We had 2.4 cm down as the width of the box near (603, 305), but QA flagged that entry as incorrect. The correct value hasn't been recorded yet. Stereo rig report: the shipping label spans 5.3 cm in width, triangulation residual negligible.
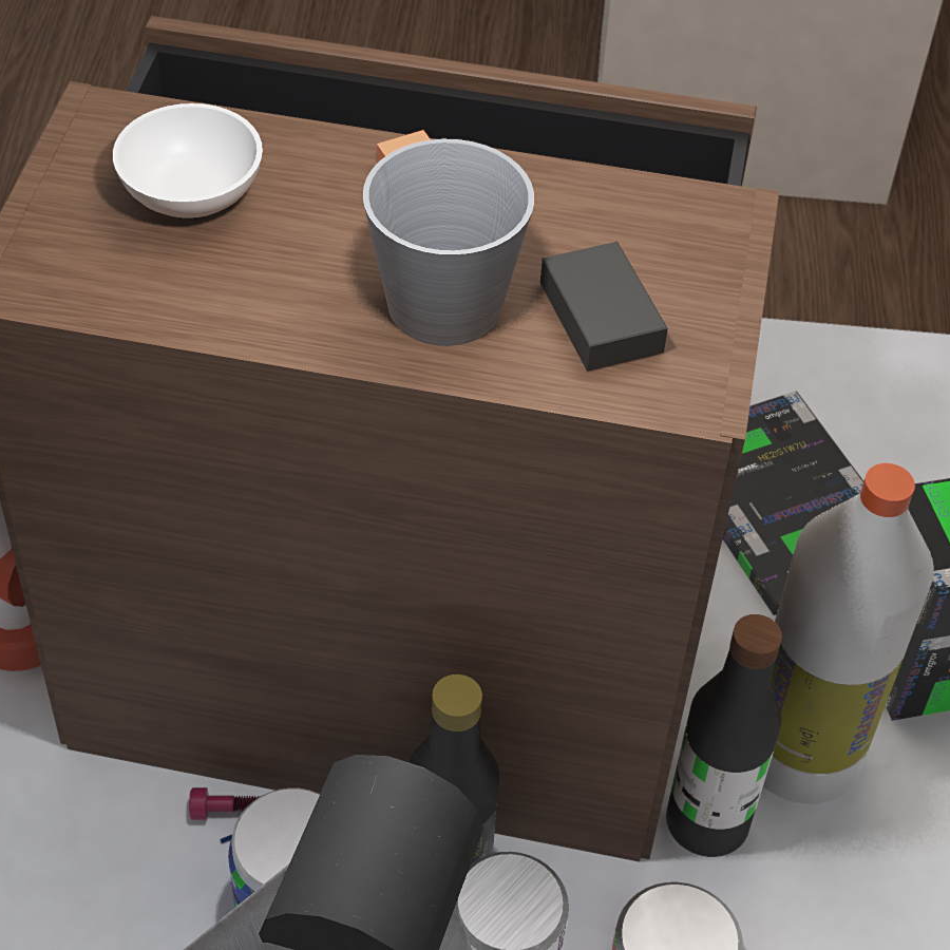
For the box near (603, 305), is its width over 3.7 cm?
Yes.

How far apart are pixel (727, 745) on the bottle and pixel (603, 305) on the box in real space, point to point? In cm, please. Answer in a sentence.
It comes to 35.2 cm.

